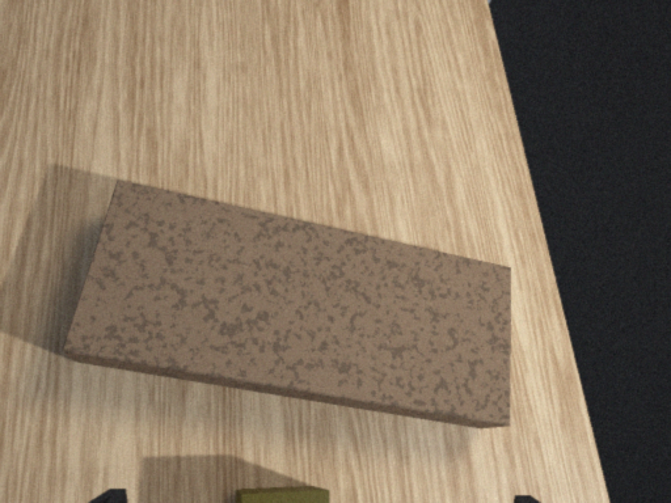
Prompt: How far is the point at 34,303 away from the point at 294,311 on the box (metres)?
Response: About 0.131 m.

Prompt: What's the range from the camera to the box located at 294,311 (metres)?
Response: About 0.268 m.

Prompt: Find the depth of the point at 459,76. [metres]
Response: About 0.393 m.

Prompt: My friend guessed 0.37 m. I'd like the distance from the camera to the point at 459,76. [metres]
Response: About 0.393 m.

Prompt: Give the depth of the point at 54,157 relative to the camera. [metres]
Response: About 0.299 m.

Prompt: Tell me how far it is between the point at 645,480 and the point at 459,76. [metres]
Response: About 0.584 m.

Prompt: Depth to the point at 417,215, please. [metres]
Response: About 0.343 m.

